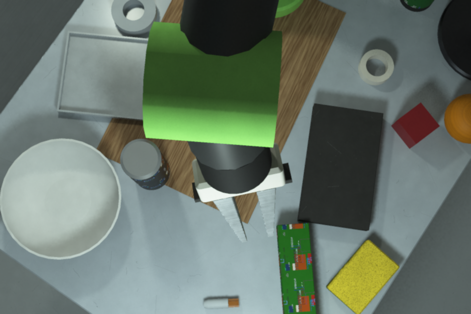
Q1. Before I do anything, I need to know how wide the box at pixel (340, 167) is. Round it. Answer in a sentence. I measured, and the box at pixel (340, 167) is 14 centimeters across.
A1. In reality, the box at pixel (340, 167) is 14 centimeters wide.

